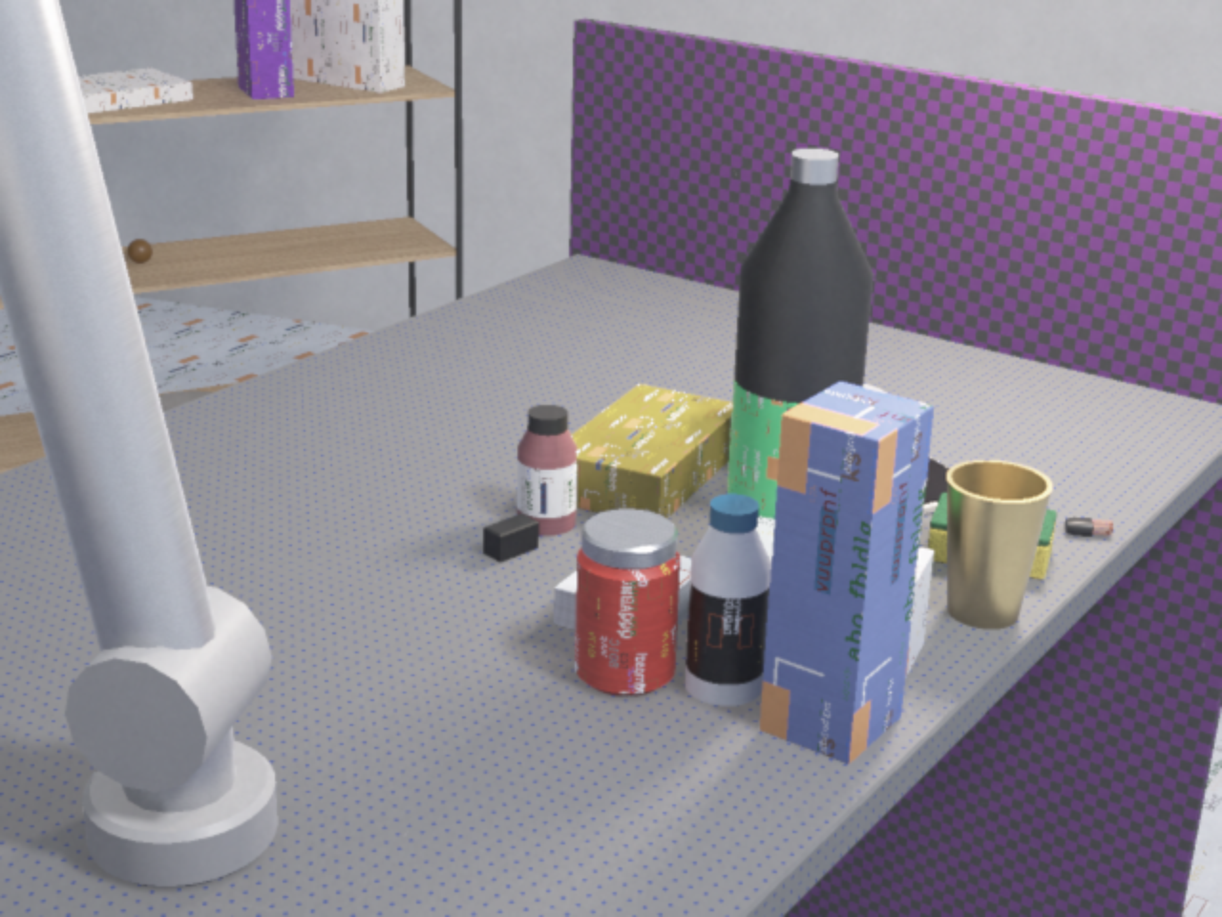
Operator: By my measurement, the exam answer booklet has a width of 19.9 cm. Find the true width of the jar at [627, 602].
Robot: 6.2 cm.
